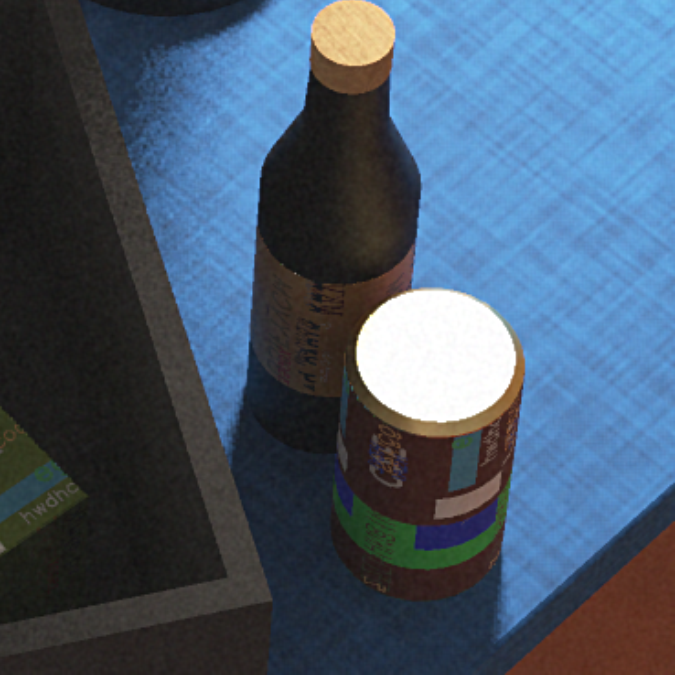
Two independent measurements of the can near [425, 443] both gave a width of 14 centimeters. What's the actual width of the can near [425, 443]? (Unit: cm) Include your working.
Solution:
Physical size = 14.0 cm (given)
There's nothing to calculate: the width is 14.0 cm.
